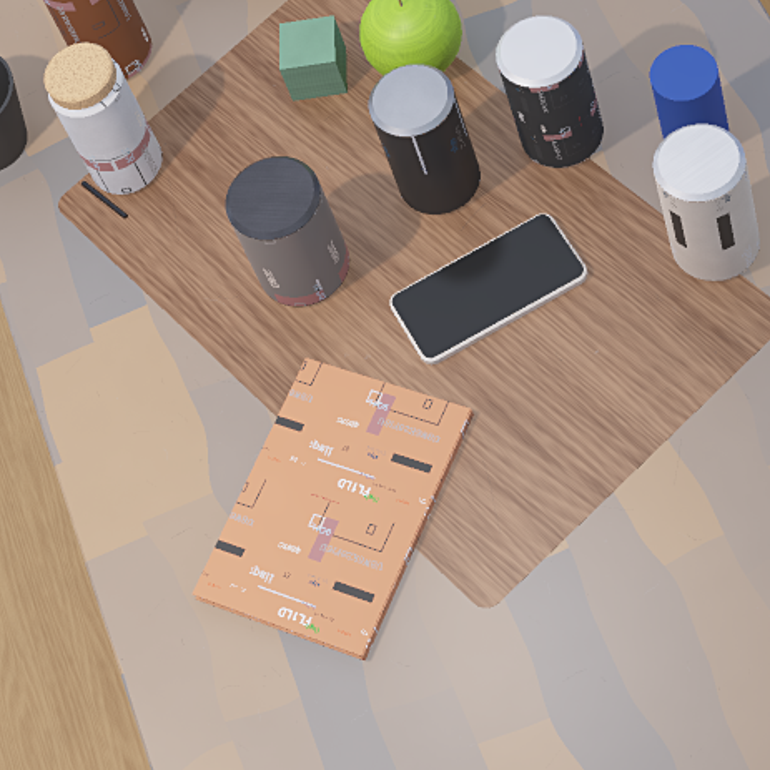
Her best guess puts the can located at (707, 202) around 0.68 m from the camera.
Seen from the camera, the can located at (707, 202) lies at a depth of 1.79 m.
